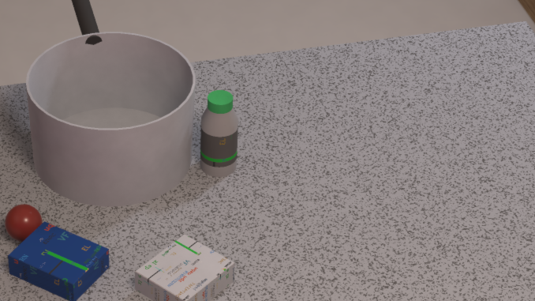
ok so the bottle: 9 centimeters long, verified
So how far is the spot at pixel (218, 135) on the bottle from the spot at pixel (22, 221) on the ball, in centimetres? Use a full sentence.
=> Measured point to point, the spot at pixel (218, 135) on the bottle and the spot at pixel (22, 221) on the ball are 21 centimeters apart.
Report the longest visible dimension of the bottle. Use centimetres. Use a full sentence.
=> The longest visible dimension of the bottle is 9 centimeters.
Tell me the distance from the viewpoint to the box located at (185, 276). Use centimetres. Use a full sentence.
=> Seen from the camera, the box located at (185, 276) lies at a depth of 141 centimeters.
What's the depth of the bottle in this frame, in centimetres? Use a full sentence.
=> The distance from the camera to the bottle is 153 centimeters.
